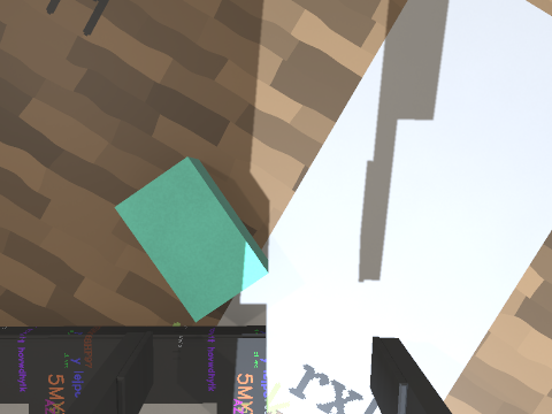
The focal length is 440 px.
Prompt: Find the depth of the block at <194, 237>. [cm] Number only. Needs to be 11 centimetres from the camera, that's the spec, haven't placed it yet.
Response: 13

